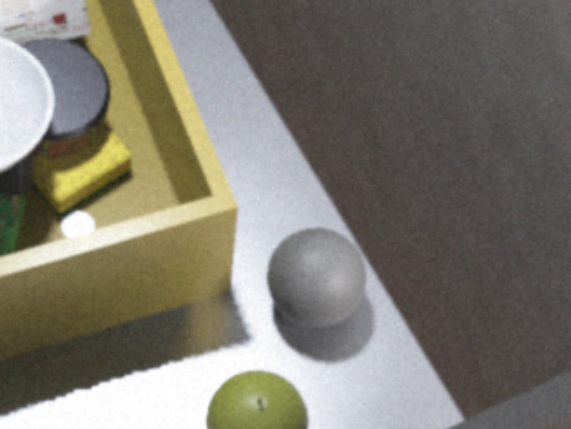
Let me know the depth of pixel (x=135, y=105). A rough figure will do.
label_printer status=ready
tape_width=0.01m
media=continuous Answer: roughly 1.22m
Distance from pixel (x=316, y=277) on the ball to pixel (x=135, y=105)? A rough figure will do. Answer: roughly 0.23m
